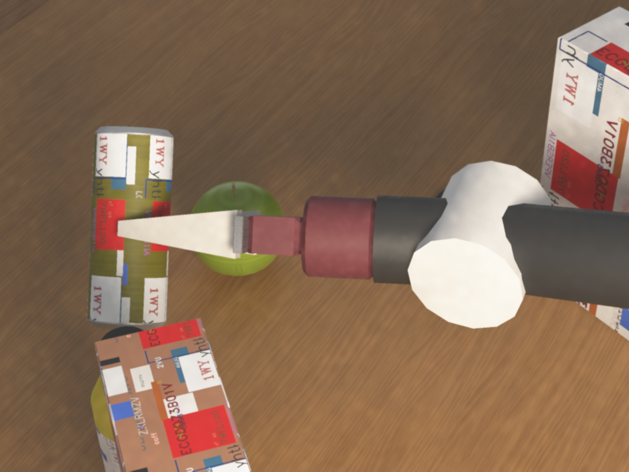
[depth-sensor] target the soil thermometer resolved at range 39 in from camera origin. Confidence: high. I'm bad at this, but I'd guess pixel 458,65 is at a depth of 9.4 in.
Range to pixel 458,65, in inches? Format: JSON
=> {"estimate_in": 47.9}
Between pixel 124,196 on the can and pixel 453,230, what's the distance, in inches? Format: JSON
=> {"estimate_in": 8.5}
